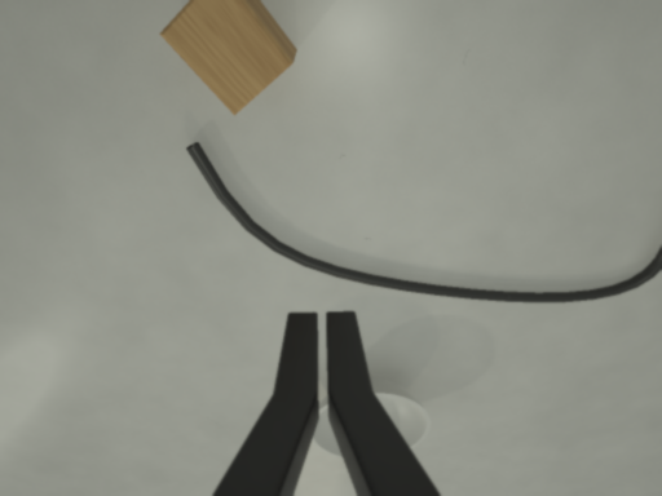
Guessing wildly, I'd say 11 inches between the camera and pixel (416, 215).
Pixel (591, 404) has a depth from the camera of 12.7 inches.
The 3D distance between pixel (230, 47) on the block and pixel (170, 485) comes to 16.3 inches.
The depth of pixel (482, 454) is 14.4 inches.
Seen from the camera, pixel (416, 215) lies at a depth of 8.4 inches.
